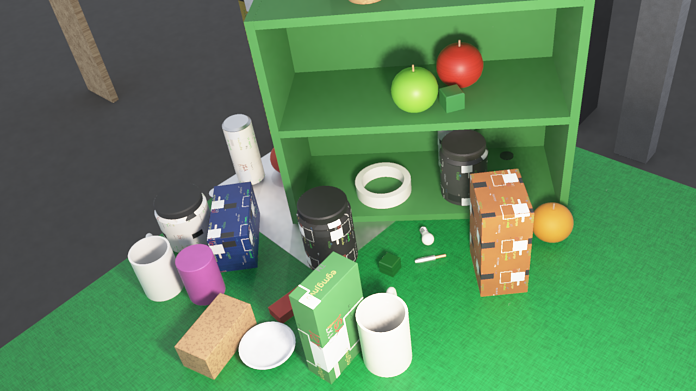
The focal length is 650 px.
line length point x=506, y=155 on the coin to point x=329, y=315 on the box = 53.9 centimeters
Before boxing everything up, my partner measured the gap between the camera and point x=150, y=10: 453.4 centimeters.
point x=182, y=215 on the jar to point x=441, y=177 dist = 46.7 centimeters
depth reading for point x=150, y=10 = 453.4 centimeters
